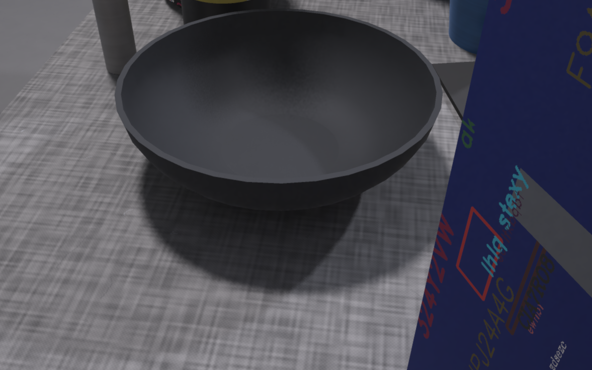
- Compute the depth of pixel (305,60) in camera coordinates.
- 373mm.
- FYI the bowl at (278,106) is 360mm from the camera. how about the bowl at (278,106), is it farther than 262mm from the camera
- Yes.
